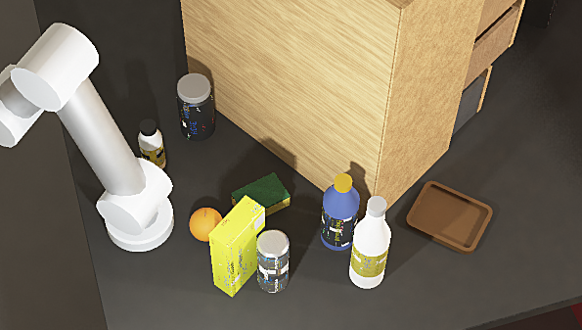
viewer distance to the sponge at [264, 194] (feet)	6
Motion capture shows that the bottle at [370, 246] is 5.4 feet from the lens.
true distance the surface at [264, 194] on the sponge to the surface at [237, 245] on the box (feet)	0.7
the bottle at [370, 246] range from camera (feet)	5.4
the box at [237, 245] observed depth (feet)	5.4
